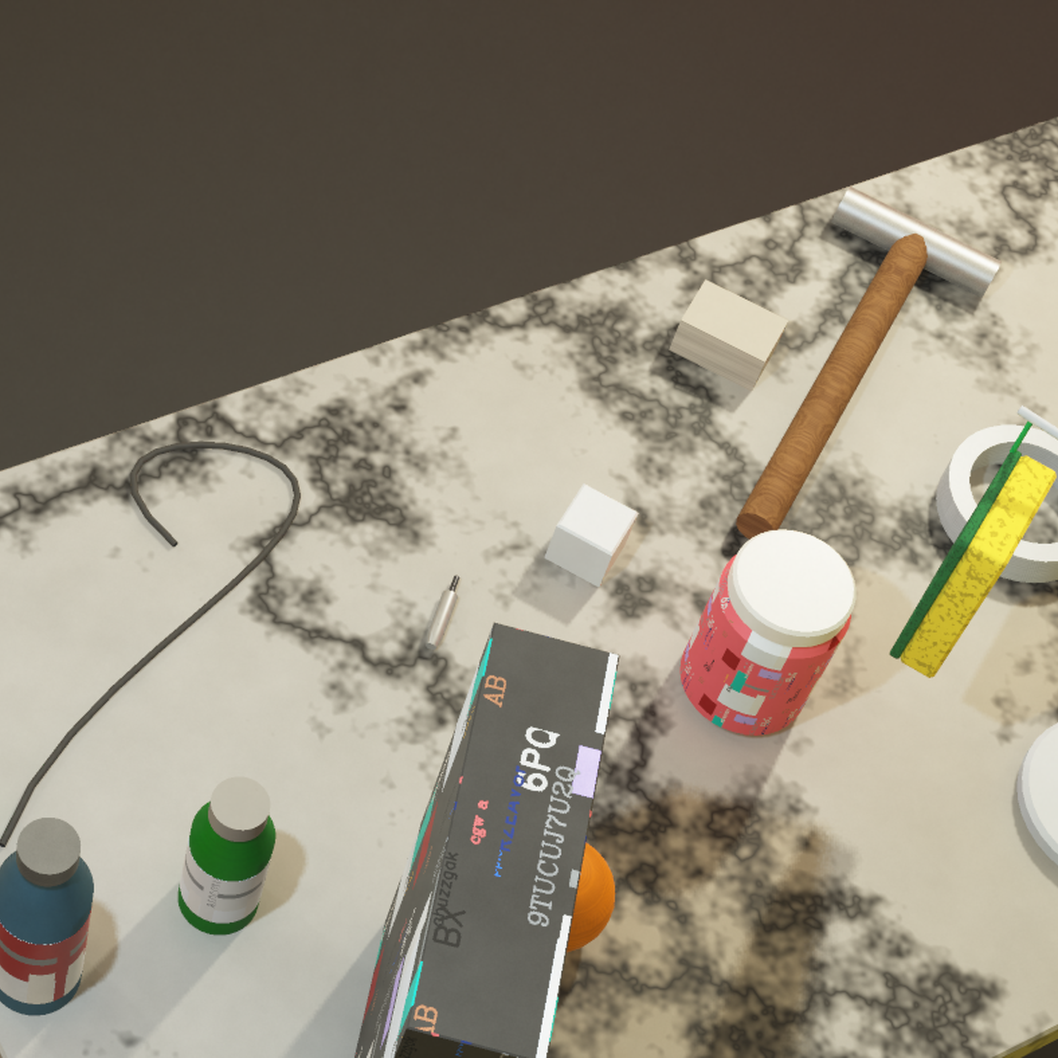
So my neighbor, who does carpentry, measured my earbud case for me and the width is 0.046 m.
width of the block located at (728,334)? I'd estimate 0.06 m.
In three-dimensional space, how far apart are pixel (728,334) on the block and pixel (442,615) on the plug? About 0.28 m apart.
